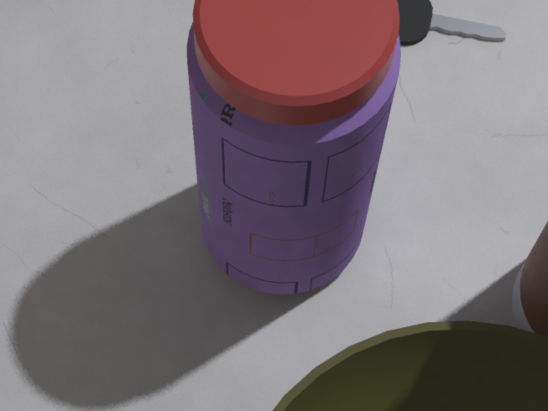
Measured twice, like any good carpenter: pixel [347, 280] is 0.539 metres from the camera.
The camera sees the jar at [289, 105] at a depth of 0.383 metres.
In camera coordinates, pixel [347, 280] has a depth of 0.539 metres.
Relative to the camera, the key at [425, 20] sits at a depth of 0.593 metres.
